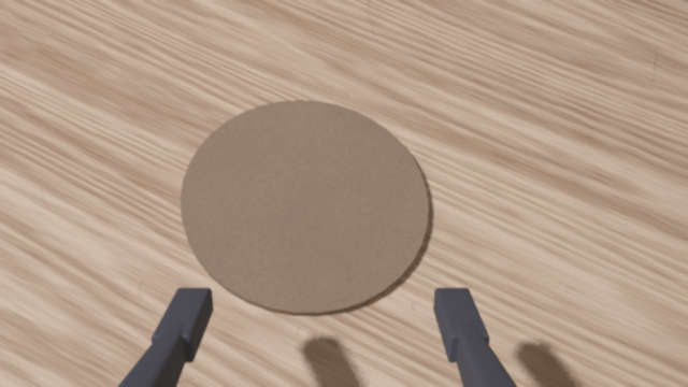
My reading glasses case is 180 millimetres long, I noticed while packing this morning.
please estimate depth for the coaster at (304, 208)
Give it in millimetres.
The depth is 215 millimetres.

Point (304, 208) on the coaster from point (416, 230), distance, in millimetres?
~45 millimetres

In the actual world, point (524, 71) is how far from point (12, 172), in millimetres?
Around 236 millimetres.

